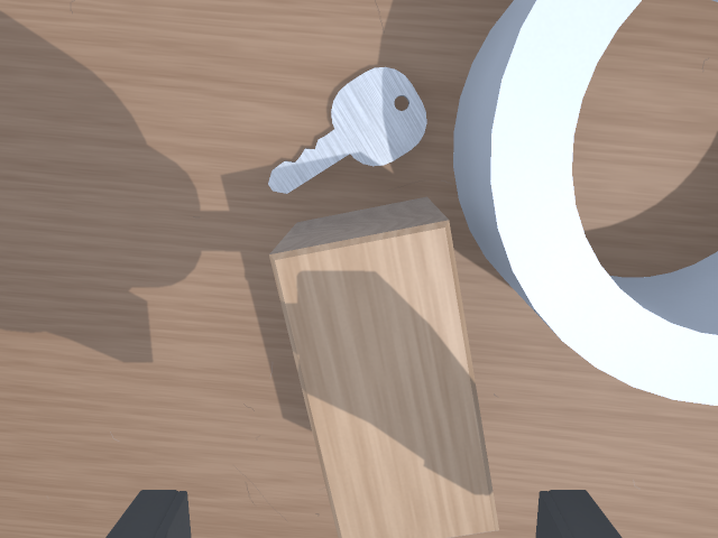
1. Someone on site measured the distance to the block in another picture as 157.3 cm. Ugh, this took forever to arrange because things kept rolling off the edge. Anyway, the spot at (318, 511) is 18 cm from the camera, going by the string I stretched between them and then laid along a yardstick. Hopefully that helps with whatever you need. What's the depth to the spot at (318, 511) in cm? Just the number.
18
